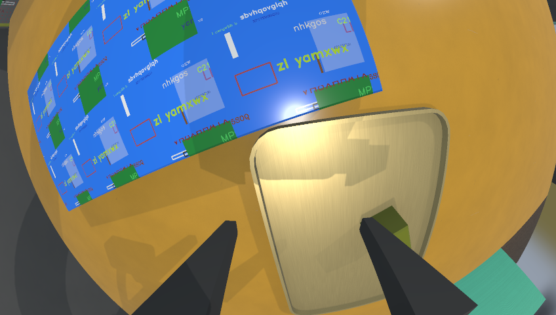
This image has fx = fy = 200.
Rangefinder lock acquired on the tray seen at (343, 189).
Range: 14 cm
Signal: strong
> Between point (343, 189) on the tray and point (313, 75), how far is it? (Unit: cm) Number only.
9.7
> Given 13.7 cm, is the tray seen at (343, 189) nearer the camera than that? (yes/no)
No.
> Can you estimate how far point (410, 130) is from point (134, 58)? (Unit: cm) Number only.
17.1
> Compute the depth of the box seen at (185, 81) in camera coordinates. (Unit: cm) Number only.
6.7
